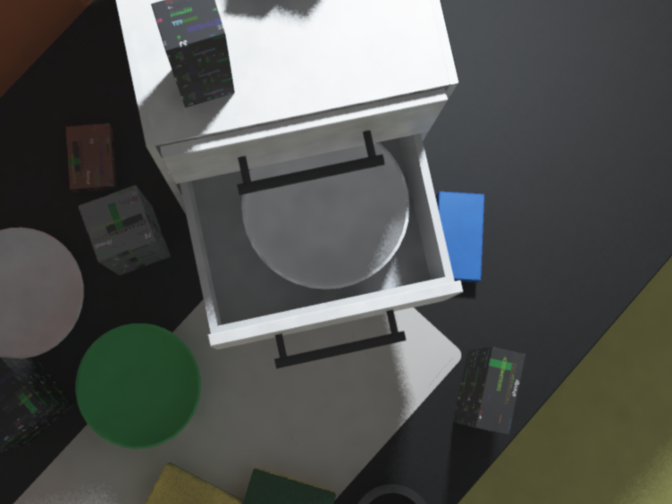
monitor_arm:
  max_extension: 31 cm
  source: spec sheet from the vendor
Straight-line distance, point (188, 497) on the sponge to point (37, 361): 25 cm.
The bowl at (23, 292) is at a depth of 155 cm.
